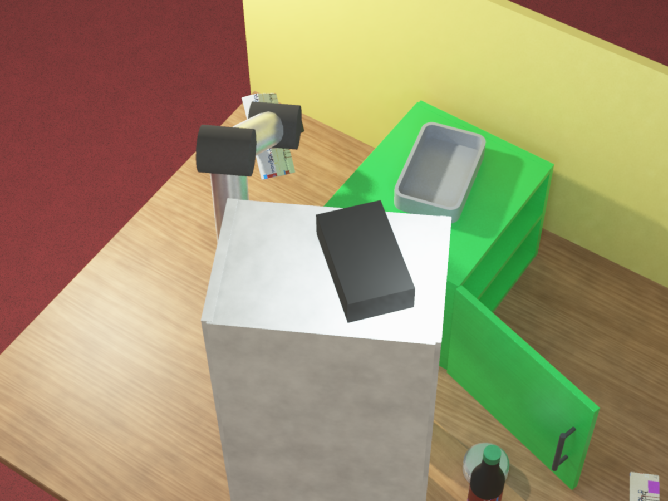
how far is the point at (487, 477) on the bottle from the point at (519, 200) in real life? approx. 0.54 meters
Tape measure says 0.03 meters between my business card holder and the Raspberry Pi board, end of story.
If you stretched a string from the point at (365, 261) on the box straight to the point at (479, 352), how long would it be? approx. 0.74 meters
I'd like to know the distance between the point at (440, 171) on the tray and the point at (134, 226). approx. 0.71 meters
